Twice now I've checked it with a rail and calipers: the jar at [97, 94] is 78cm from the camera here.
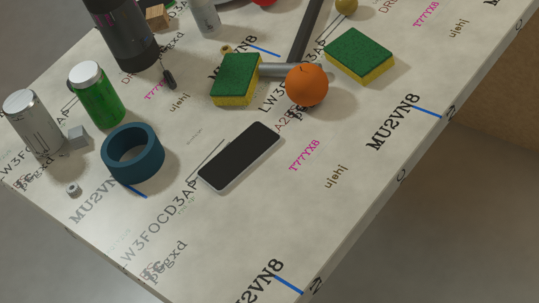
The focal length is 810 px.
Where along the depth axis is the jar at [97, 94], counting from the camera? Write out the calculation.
Depth = 78.0 cm (from the question)
There's nothing to calculate: the depth is 78.0 cm.
